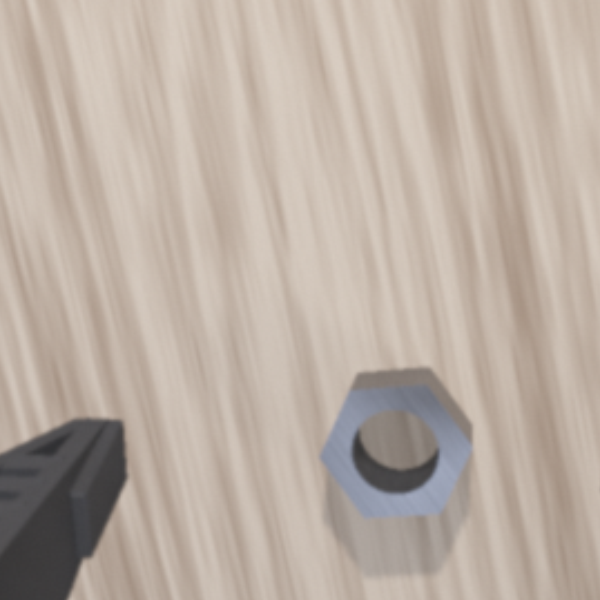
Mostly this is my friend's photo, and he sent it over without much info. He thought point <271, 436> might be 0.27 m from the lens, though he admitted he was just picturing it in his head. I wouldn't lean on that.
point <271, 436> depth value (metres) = 0.203
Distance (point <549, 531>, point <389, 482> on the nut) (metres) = 0.035
